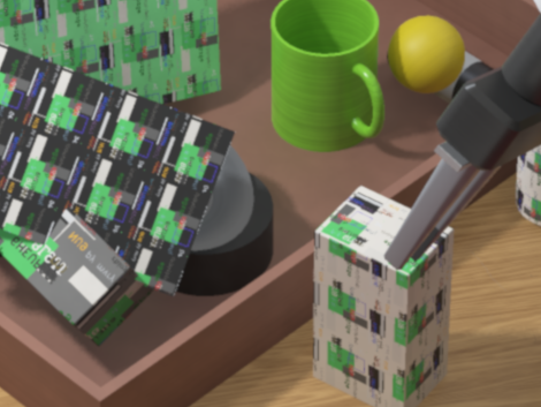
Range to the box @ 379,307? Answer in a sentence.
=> The box @ 379,307 sits 2.46 m from the camera.
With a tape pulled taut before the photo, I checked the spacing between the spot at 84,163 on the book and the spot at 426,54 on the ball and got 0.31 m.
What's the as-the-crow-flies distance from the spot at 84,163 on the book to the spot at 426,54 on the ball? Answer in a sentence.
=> Measured point to point, the spot at 84,163 on the book and the spot at 426,54 on the ball are 0.31 m apart.
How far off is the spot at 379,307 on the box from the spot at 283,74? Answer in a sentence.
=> In the real scene, the spot at 379,307 on the box and the spot at 283,74 are separated by 0.3 m, point to point.
